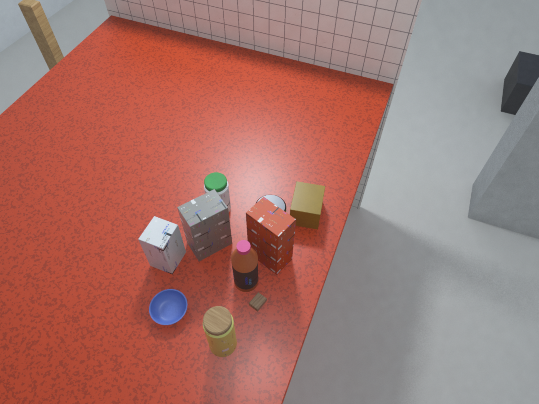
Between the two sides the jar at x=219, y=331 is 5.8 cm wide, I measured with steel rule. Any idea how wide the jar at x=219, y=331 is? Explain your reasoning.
Physical span = 5.8 cm, as given
Answer: 5.8 cm
